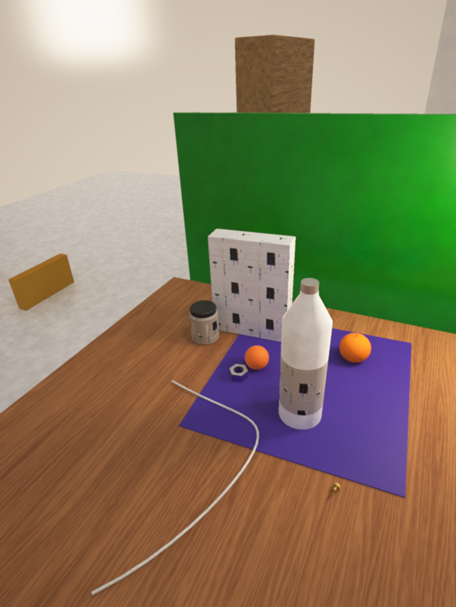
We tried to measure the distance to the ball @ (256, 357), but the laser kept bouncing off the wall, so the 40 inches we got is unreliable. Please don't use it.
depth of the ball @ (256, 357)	35.9 inches.
